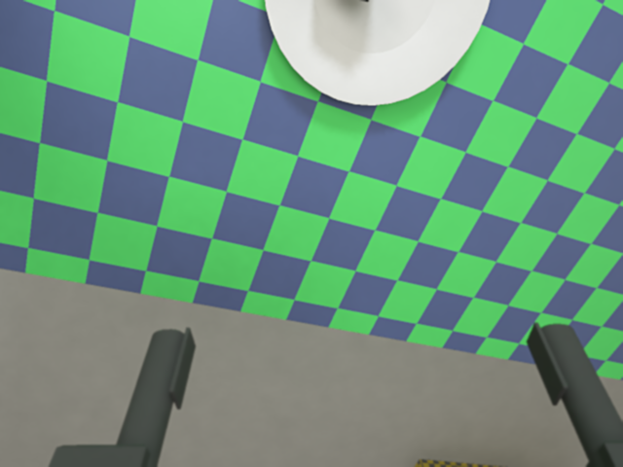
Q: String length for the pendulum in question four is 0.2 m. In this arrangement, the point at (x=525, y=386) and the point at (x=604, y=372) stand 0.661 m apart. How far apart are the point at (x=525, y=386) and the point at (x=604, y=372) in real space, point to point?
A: 0.661 m.
